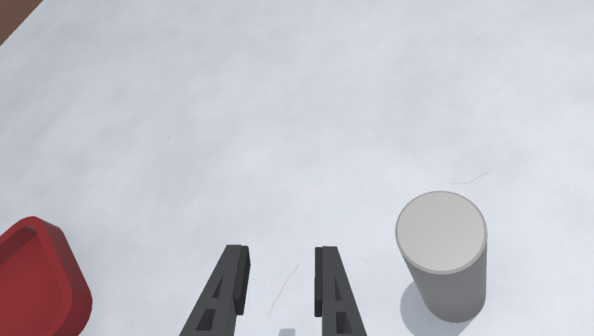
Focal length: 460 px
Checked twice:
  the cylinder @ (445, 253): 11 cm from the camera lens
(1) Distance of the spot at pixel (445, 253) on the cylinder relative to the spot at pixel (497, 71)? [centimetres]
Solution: roughly 12.2 cm
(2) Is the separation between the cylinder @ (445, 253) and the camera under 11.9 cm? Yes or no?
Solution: yes
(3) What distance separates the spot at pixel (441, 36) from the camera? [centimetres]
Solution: roughly 22 cm
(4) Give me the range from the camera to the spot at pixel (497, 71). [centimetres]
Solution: roughly 20.1 cm
